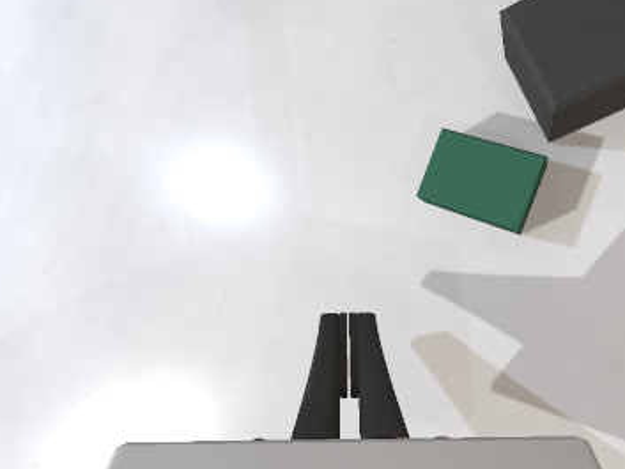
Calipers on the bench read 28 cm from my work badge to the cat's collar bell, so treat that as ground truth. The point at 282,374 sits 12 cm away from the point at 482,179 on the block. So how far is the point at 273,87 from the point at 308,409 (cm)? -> 15.4 cm.
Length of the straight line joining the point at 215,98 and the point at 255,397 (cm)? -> 14.7 cm.
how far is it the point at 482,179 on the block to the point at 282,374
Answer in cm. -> 12 cm.
